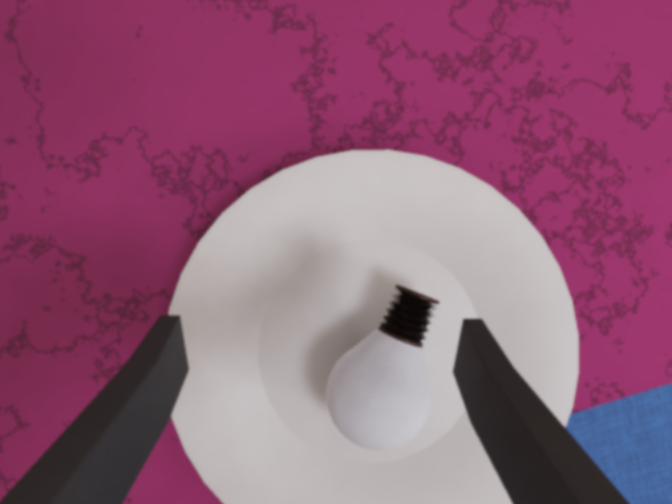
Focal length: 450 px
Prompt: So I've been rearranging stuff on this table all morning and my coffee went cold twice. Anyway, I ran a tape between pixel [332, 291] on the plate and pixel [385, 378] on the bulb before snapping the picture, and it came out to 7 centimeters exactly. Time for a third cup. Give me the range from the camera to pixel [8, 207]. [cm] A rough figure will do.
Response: 27

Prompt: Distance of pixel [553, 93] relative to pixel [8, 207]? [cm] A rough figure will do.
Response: 35

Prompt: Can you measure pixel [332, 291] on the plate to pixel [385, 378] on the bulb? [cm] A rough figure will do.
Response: 7

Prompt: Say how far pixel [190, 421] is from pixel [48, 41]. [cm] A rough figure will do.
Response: 24

